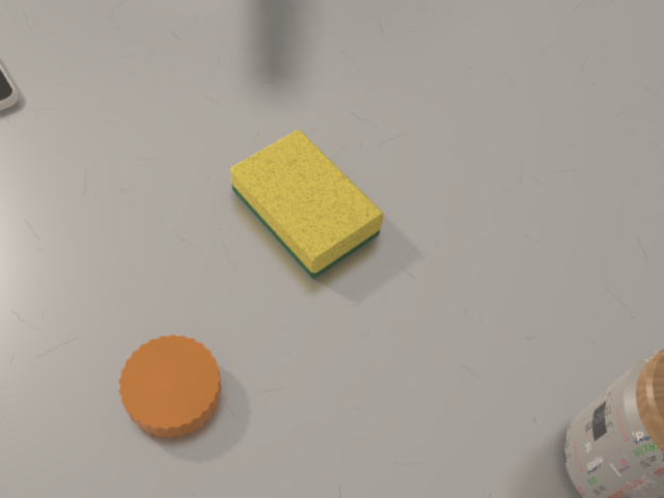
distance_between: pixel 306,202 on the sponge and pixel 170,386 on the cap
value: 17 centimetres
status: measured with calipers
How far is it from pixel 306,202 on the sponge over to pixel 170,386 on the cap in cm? 17 centimetres
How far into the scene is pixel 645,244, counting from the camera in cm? around 58 centimetres
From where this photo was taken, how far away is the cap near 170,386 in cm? around 46 centimetres
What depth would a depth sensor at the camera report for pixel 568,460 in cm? around 47 centimetres
